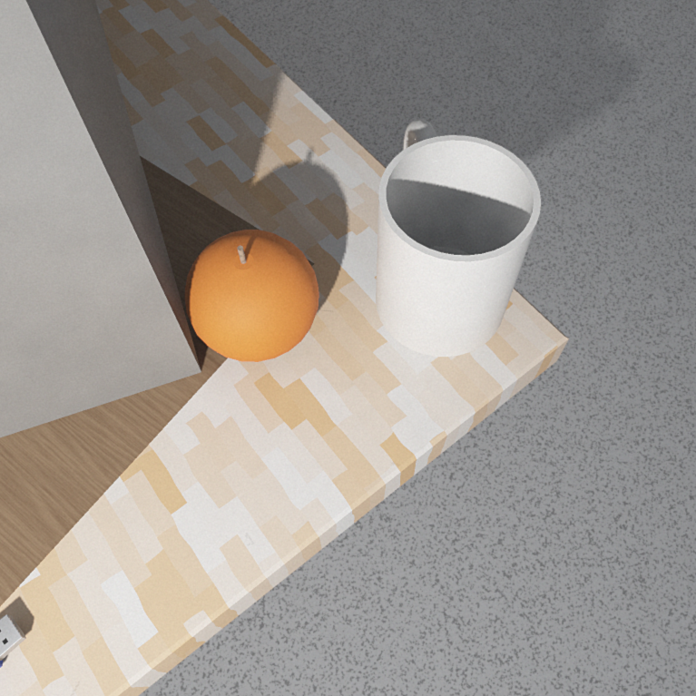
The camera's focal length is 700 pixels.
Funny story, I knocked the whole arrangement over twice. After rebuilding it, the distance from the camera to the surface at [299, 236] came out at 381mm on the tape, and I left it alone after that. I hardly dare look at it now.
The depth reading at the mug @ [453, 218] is 349mm.
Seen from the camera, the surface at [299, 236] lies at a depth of 381mm.
